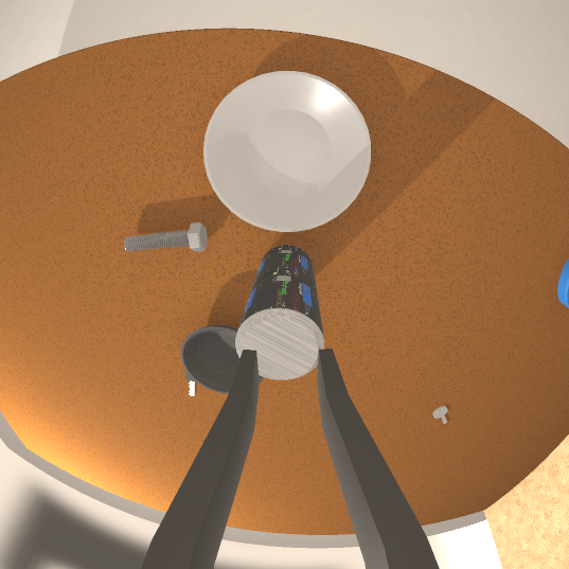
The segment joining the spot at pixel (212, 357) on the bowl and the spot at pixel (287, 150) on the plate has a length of 24.8 cm.
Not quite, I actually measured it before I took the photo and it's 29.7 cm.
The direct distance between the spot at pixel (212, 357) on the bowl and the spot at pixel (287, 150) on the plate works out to 29.7 cm.
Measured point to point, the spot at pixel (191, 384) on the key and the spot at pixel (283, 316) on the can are 32 cm apart.
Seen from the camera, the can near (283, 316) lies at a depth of 17.9 cm.
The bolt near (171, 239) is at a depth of 30.2 cm.
